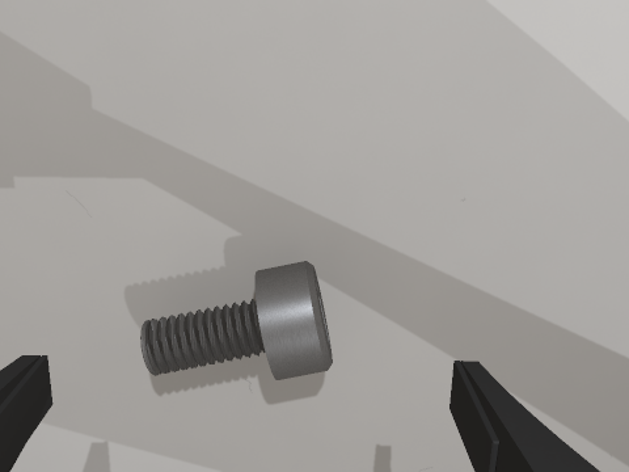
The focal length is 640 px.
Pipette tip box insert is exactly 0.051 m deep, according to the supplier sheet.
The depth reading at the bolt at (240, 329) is 0.212 m.
